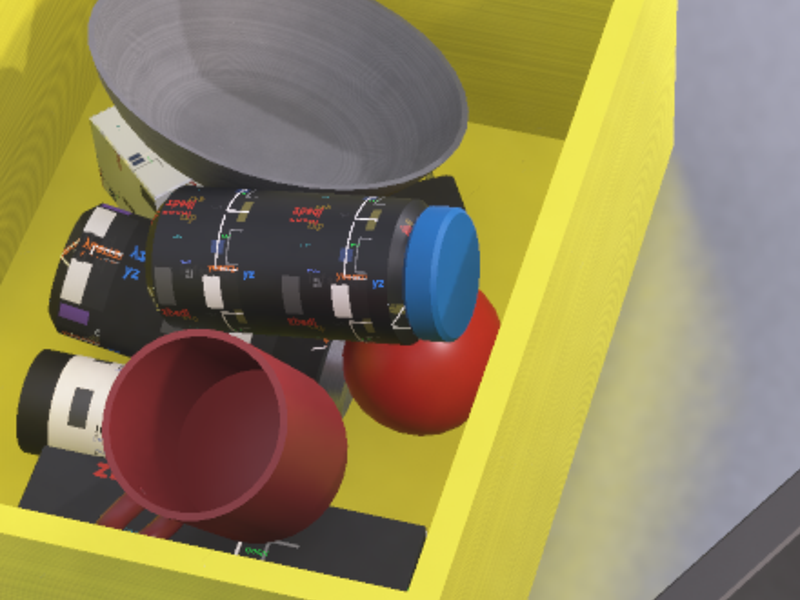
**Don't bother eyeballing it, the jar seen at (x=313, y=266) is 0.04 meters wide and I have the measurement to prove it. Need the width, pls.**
0.04 meters

